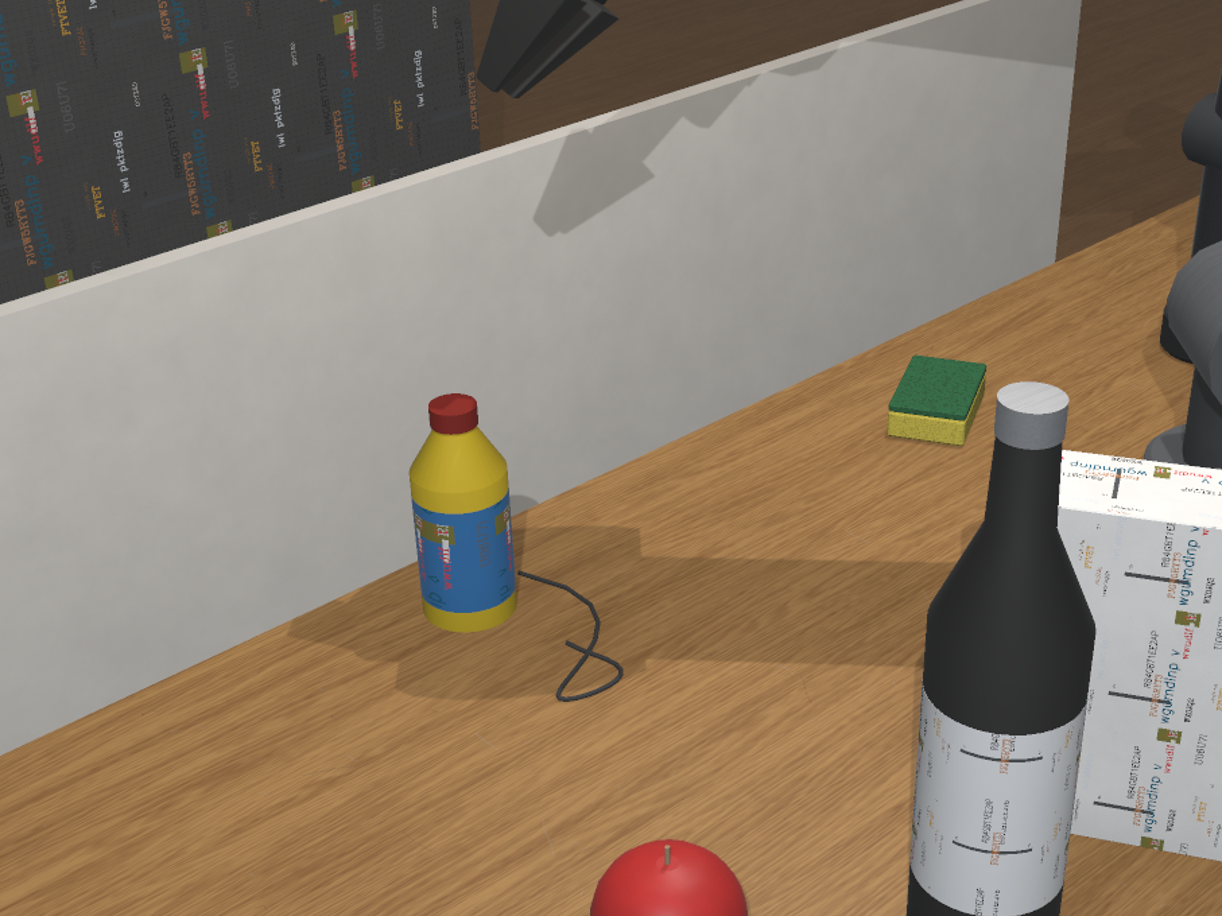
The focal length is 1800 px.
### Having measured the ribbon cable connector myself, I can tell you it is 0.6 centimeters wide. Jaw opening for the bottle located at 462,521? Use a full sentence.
The bottle located at 462,521 has a width of 6 centimeters.

